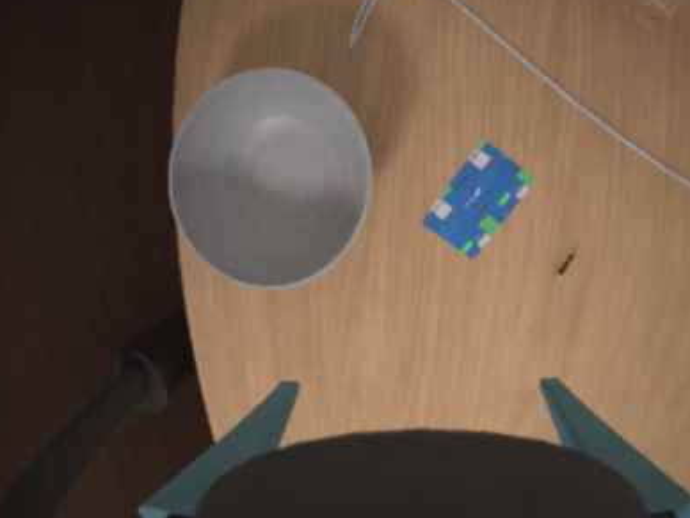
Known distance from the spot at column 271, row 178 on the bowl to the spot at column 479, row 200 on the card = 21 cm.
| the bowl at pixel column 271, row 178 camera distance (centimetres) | 40.4 |
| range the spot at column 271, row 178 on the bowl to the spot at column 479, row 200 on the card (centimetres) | 21 |
